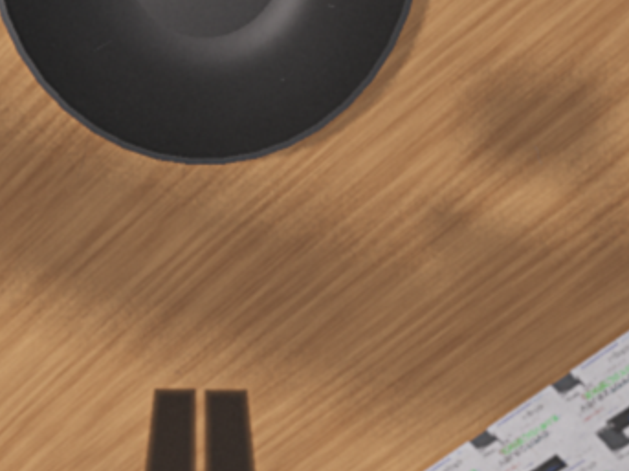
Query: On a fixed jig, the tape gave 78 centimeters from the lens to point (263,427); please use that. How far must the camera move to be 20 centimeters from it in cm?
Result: 58 centimeters
